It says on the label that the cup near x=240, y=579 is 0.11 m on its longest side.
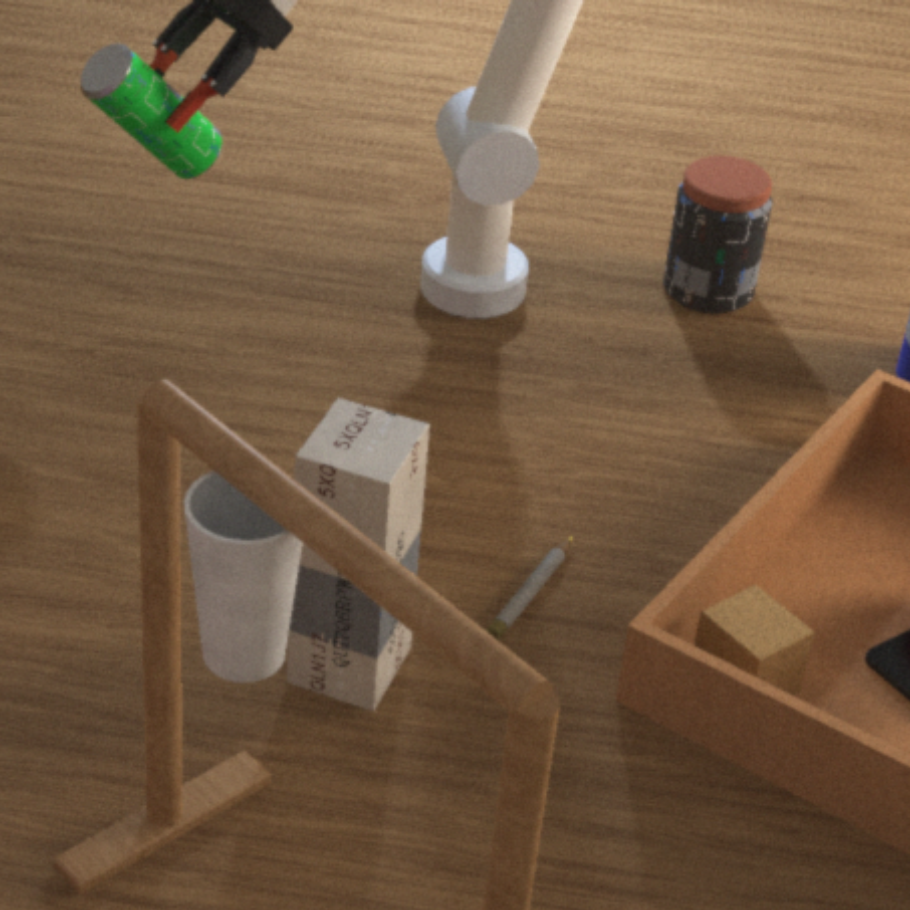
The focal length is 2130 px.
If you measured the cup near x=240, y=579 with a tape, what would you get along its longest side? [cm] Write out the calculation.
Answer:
True span = 11.0 cm, as given
There's nothing to calculate: the length is 11.0 cm.
